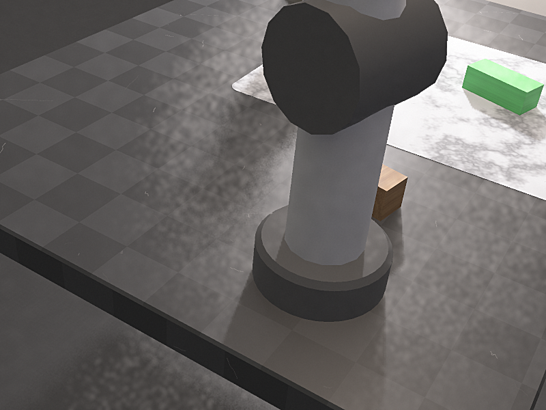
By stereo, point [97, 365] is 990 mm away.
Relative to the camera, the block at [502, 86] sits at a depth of 564 mm.
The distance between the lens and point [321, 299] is 349 mm.
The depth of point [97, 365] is 990 mm.
